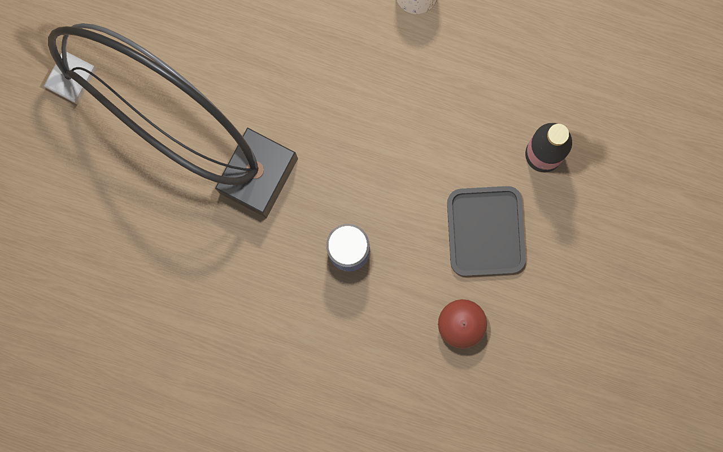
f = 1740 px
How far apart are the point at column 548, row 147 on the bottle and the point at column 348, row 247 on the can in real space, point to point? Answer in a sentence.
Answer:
My estimate is 0.34 meters.
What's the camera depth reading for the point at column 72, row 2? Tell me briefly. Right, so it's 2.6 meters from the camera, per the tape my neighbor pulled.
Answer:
2.6 meters from the camera.
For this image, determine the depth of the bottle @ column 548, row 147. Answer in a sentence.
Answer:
It's 2.41 meters away.
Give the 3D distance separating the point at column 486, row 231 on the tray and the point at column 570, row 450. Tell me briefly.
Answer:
Straight line: 0.34 meters.
